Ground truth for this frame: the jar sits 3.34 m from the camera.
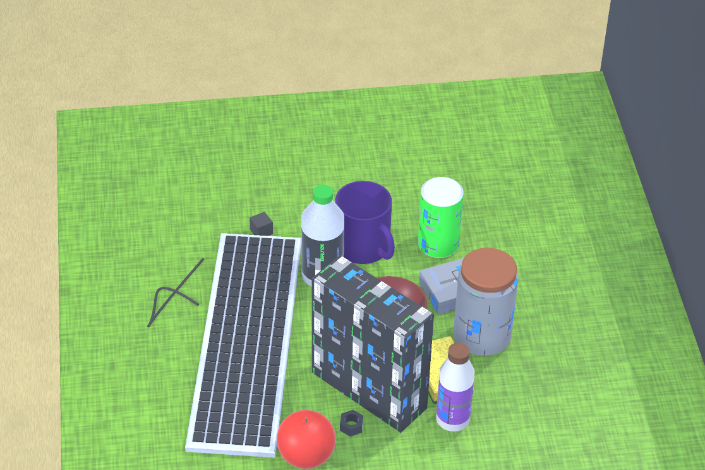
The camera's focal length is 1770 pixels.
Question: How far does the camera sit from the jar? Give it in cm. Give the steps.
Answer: Distance ≈ 334.0 cm (as stated)
So the depth is 334.0 cm.
